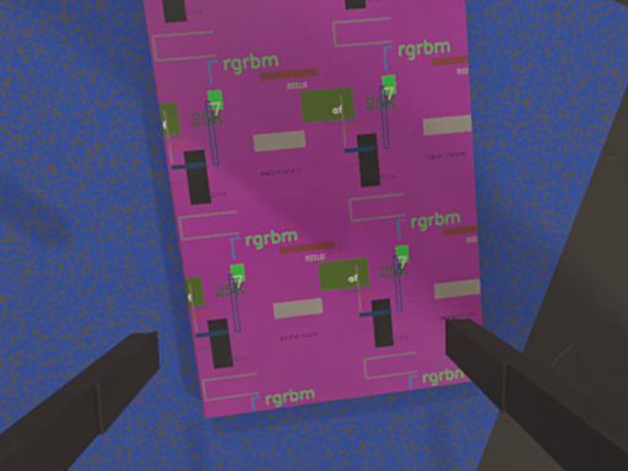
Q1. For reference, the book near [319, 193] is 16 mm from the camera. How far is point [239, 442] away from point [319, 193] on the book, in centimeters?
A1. 13.1 cm

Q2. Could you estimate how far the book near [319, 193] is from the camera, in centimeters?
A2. About 16.2 cm, going by the photo. Is 16 mm a typo?

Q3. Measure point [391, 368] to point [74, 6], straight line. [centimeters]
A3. 21.5 cm

